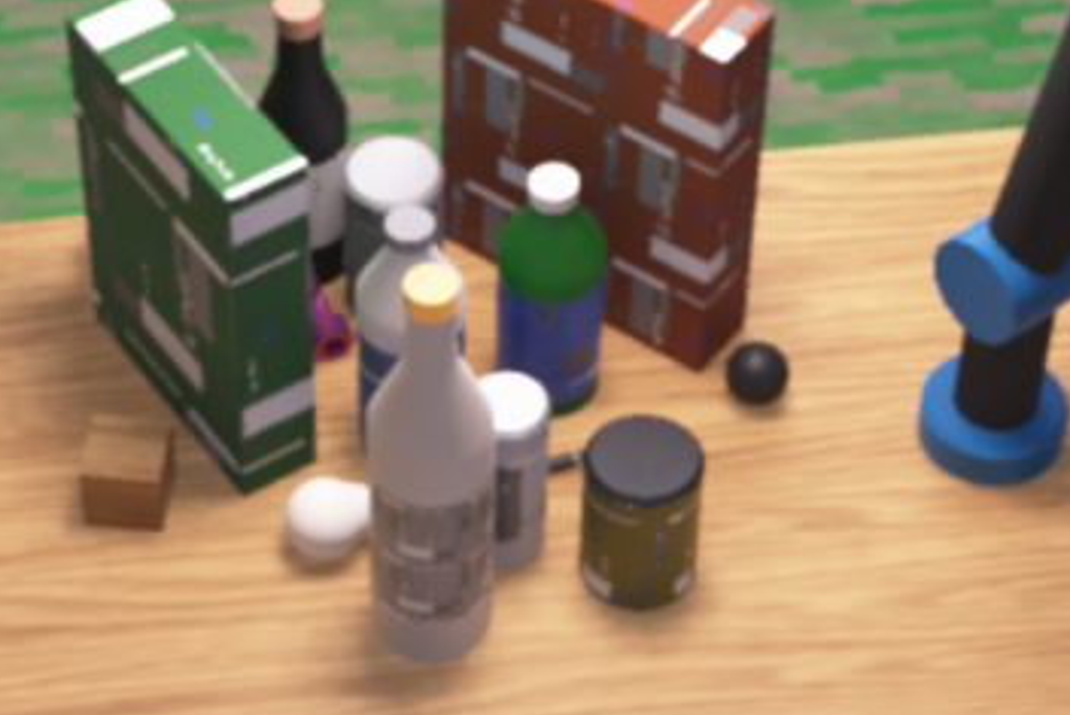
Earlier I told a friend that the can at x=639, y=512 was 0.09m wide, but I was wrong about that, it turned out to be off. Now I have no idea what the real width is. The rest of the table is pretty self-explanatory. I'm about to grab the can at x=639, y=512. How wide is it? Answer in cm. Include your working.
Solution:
Distance ≈ 217.9 cm
Edges: (583, 509), (701, 515)
Span in pixels = √((701 − 583)² + (515 − 509)²) = 118 px
Focal length ≈ 3590 px
True span = distance × span in pixels ÷ focal length = 217.9 × 118 ÷ 3590 = 7.2 cm
